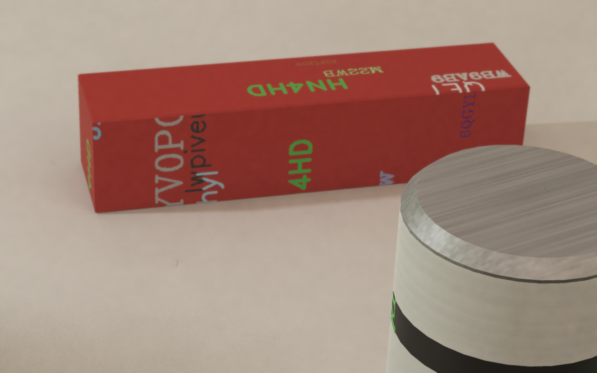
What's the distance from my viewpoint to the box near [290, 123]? 63.3 centimetres
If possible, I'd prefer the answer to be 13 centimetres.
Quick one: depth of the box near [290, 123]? 63.3 centimetres
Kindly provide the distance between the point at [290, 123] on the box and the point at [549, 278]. 25.7 centimetres
